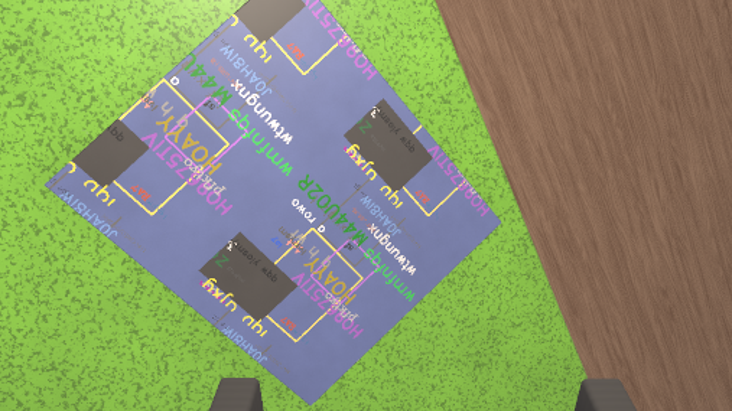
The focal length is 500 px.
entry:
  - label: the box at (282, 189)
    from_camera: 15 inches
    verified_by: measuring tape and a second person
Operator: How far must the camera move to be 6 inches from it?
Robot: 9 inches
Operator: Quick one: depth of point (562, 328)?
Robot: Roughly 19.3 inches
